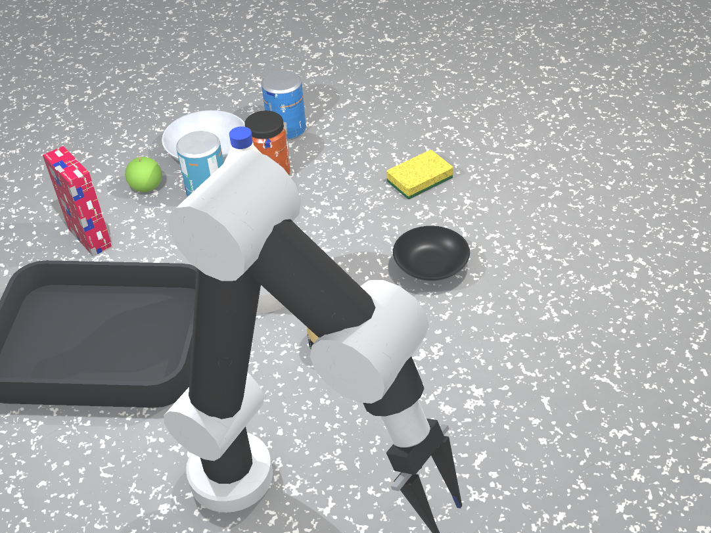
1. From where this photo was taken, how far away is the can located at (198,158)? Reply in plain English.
It's 1.58 meters away.
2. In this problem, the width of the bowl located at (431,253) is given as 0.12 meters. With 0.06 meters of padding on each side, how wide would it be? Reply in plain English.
Going by the figure you gave, it's 0.24 meters.
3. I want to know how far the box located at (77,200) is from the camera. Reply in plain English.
The camera is 1.44 meters from the box located at (77,200).
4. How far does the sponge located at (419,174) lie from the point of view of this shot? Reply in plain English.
It's 1.61 meters away.
